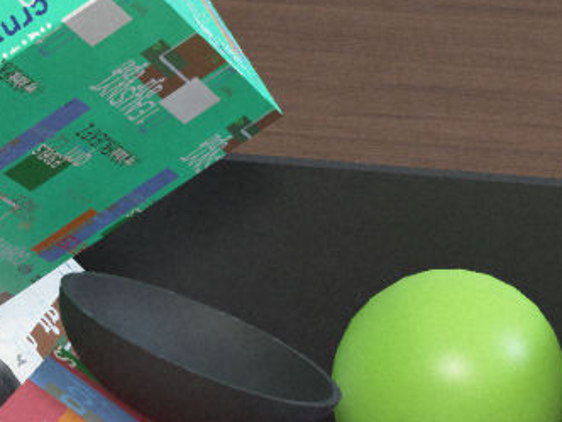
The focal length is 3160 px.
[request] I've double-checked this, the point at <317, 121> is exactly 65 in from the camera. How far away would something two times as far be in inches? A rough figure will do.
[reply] 130
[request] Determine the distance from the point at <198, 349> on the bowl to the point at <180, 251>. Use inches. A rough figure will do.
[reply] 5
